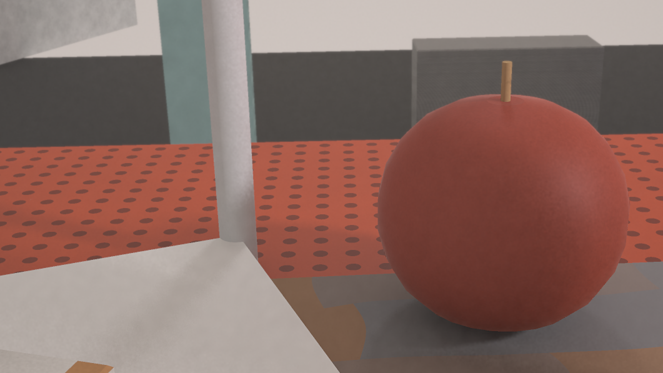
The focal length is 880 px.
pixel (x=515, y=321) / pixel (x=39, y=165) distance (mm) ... 242
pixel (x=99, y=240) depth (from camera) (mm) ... 307
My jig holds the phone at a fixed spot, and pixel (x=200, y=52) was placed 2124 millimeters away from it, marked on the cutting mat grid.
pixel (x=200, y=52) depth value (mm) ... 2124
